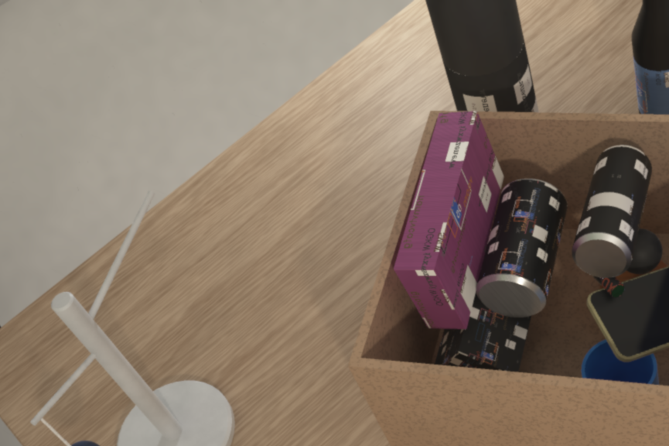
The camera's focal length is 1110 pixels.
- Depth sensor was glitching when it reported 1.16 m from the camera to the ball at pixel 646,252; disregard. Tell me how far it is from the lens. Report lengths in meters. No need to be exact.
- 1.03 m
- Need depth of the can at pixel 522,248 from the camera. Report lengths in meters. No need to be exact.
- 1.02 m
